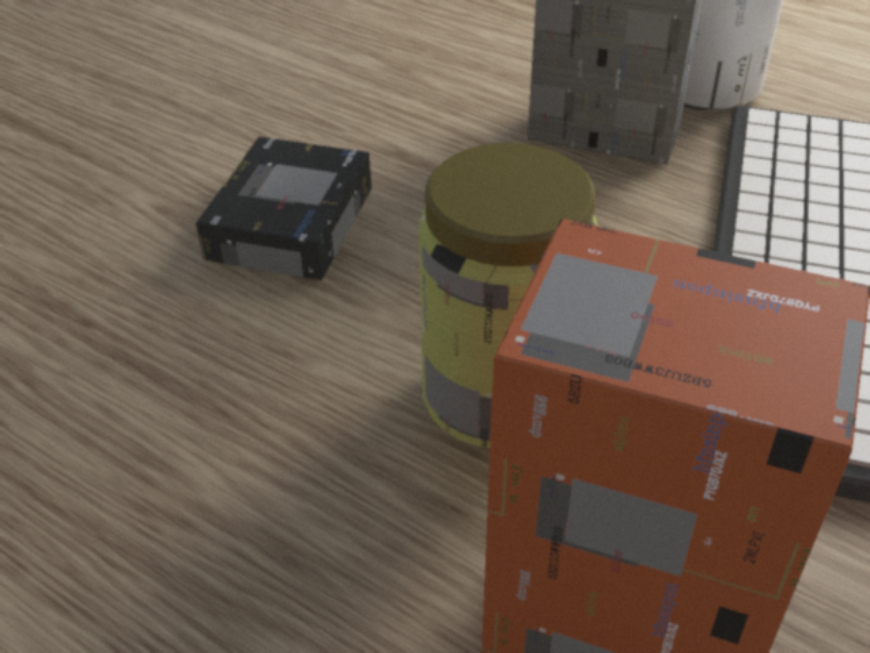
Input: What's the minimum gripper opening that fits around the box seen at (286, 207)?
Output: About 7.9 cm.
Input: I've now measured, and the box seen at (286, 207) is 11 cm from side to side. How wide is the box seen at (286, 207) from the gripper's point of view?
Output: 11 cm.
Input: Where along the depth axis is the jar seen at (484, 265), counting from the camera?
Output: About 55 cm.
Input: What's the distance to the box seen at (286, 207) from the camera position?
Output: About 77.9 cm.
